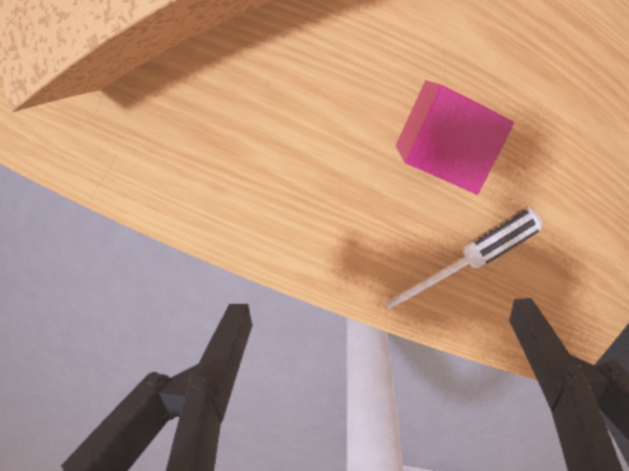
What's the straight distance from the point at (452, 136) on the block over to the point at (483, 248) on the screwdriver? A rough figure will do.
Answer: 9 cm
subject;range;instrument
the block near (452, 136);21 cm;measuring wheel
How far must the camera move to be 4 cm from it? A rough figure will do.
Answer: 17 cm
